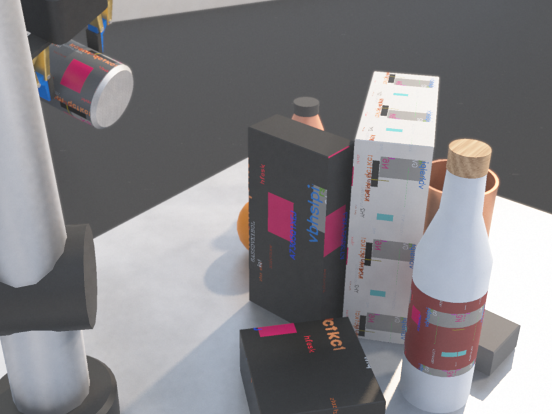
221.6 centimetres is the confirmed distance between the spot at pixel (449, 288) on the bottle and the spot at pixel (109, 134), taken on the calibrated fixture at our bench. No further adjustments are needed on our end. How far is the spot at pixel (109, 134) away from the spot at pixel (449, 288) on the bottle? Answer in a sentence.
I get 221.6 centimetres.
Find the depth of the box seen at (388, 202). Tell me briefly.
Depth: 67.5 centimetres.
